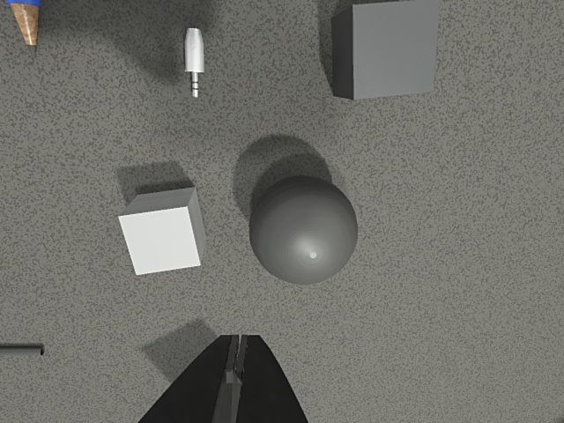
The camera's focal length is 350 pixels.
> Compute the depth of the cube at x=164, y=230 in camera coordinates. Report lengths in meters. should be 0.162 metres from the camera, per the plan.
0.2 metres
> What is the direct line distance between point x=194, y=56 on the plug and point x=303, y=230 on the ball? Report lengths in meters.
0.115 metres
